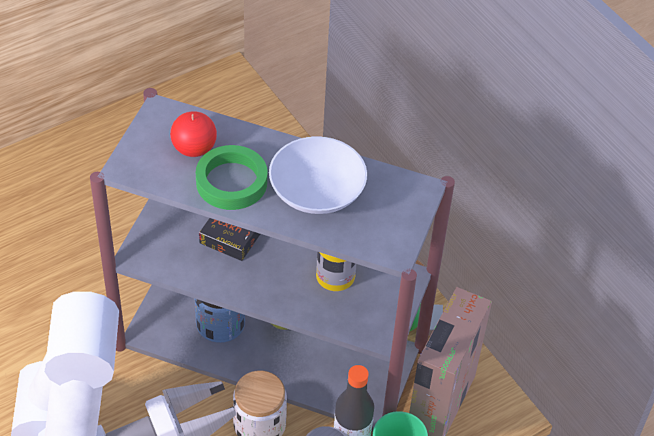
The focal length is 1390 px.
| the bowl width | 14 cm |
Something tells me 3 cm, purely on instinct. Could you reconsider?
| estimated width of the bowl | 14 cm |
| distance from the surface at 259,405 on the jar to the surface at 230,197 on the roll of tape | 38 cm |
